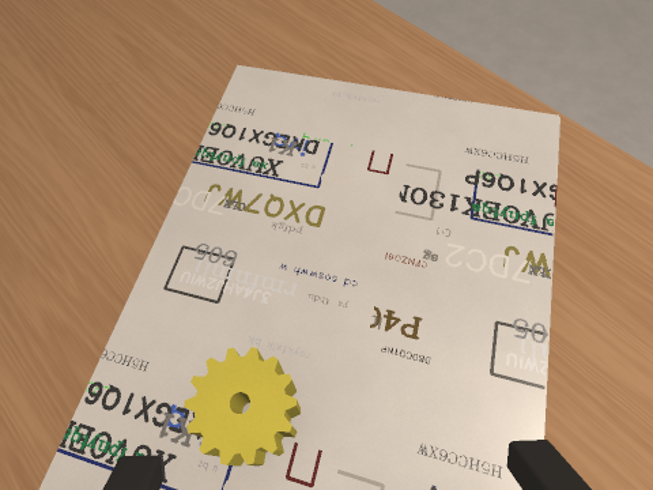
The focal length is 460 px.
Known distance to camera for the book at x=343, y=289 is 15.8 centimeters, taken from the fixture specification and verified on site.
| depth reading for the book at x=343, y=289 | 15.8 centimeters. |
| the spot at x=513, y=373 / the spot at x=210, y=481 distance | 9.7 centimeters. |
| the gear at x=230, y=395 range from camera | 12.3 centimeters. |
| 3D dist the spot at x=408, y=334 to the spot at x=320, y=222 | 5.1 centimeters. |
